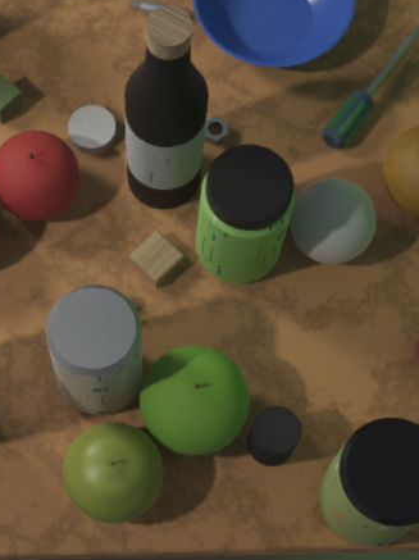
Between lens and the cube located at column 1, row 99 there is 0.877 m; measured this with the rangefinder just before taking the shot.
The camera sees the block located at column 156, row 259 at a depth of 0.85 m.
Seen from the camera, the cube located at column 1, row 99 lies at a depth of 0.877 m.
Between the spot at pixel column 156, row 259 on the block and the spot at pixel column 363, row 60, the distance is 0.221 m.
